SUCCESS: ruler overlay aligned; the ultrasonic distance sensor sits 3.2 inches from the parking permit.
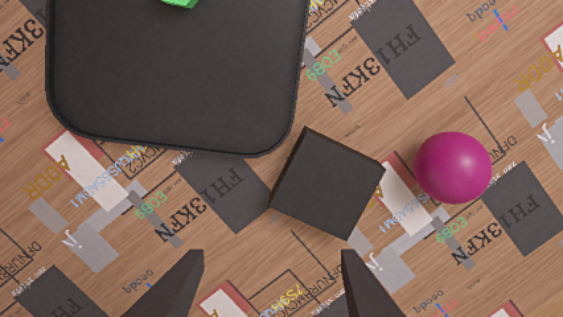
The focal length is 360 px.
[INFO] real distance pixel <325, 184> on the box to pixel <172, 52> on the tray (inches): 6.2
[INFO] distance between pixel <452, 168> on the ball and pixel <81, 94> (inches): 11.3
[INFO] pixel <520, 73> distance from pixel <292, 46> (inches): 7.5
